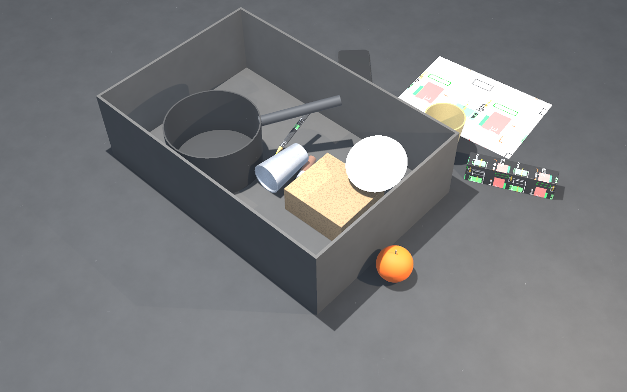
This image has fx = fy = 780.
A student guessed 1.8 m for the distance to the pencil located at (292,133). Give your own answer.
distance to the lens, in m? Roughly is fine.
1.6 m
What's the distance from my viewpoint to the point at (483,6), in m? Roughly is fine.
2 m
